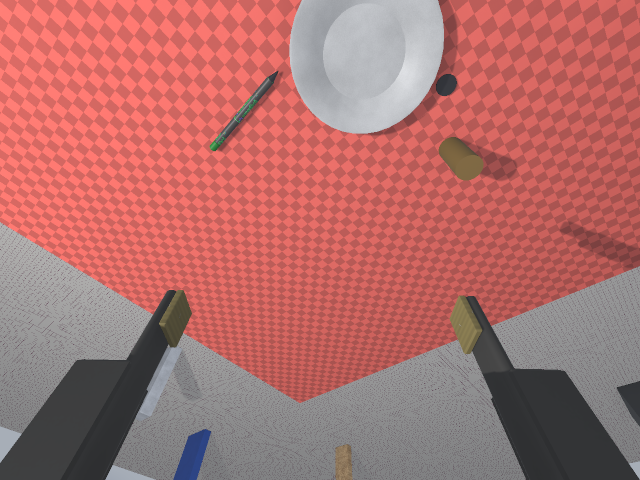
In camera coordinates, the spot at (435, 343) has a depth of 59.4 cm.
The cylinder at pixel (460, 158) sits 31.8 cm from the camera.
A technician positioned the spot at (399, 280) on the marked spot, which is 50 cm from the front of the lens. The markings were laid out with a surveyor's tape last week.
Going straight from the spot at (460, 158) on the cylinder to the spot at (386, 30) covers 14.9 cm.
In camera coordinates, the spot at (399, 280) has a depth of 50 cm.
